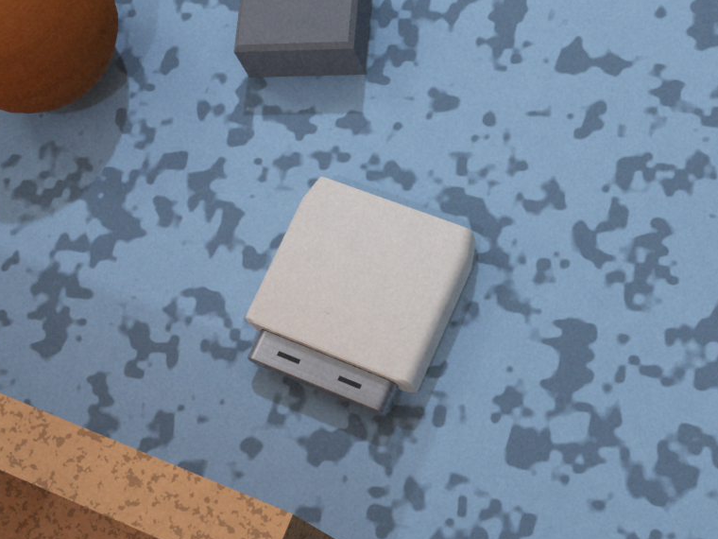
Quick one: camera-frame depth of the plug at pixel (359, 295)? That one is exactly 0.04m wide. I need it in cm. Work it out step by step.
Actual span ≈ 4.0 cm (as stated)
Edge pixels: (274, 257), (442, 332)
Span in pixels = √((442 - 274)² + (332 - 257)²) = 184 px
Focal length ≈ 1300 px
Depth = focal length · actual span / span in pixels = 1300 · 4.0 / 184 = 28.3 cm
